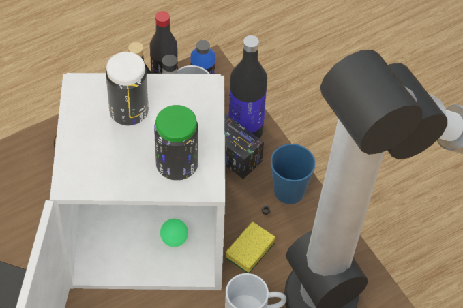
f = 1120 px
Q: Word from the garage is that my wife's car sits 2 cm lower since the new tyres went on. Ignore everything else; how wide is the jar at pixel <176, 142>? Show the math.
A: Depth ≈ 189.8 cm
Endpoints: (155, 142), (198, 142)
Span in the image = 198 - 155 = 43 px
True span = depth × span in the image / focal length = 189.8 × 43 / 1120 = 7.3 cm
